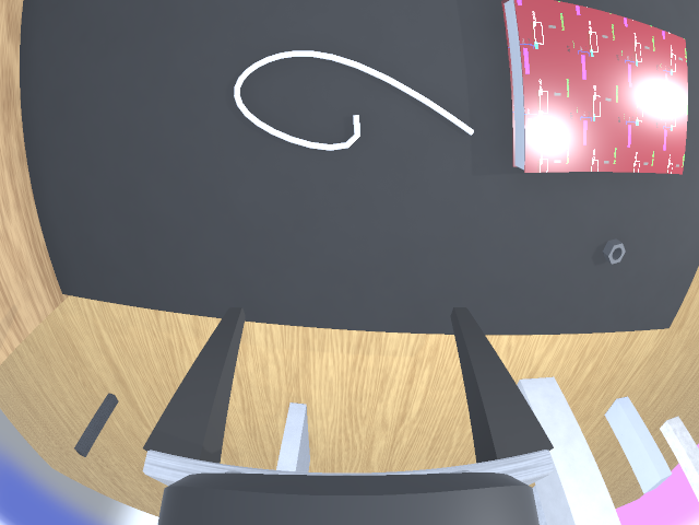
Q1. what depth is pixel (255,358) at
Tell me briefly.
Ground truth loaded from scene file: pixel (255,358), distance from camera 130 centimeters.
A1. 130 centimeters, as you mentioned.

